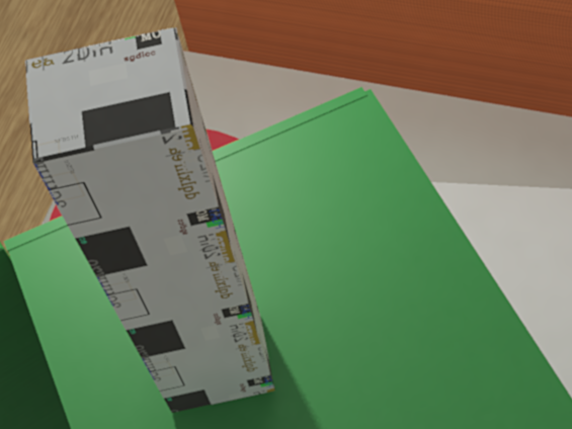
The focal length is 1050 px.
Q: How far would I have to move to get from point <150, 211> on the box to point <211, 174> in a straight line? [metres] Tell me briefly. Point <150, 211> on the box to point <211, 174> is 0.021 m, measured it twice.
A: I get 0.021 m.
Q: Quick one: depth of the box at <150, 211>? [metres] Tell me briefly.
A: The depth is 0.306 m.
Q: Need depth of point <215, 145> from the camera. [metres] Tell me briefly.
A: 0.851 m.
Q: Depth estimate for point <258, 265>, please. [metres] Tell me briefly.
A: The camera is 0.465 m from point <258, 265>.
